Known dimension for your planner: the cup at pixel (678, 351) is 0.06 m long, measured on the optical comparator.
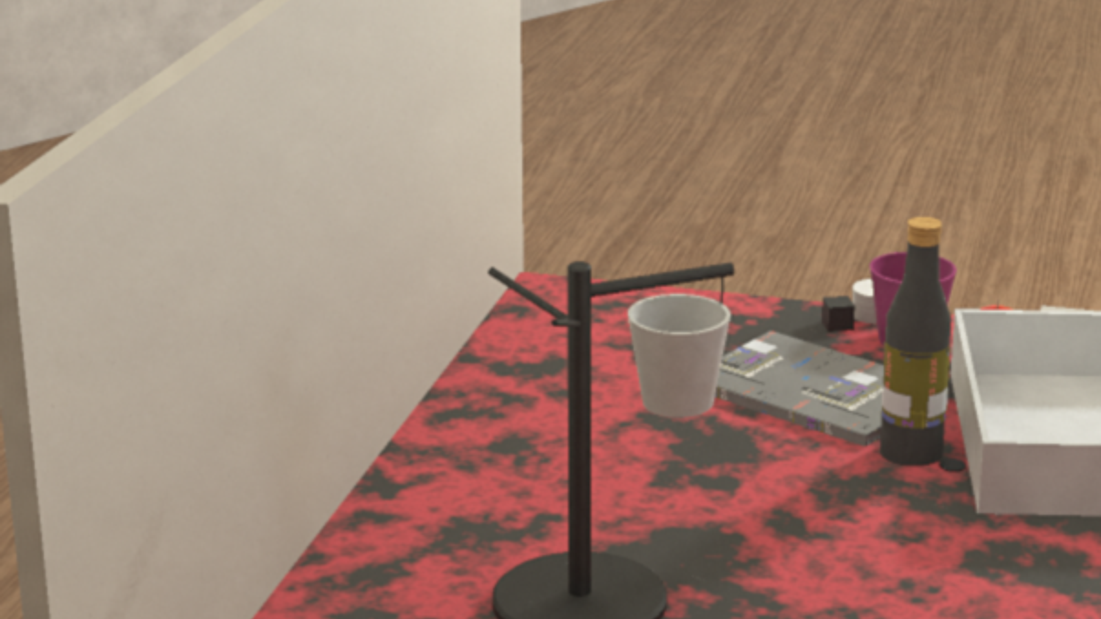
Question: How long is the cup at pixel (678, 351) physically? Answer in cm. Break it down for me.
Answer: Actual span = 6.0 cm (from the question)
There's nothing to calculate: the length is 6.0 cm.
